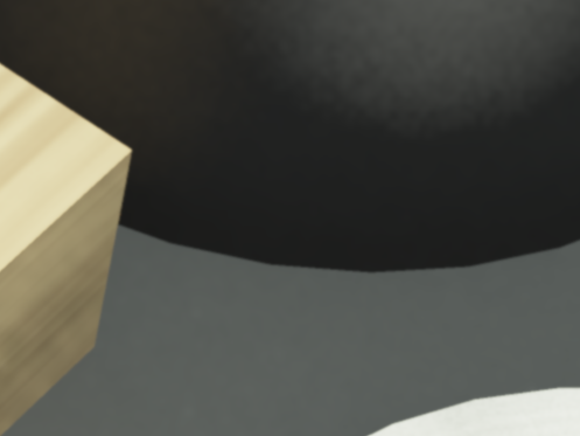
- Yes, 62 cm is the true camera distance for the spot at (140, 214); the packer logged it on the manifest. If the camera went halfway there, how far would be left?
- It works out to 31 cm.
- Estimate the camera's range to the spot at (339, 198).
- 61.2 cm.
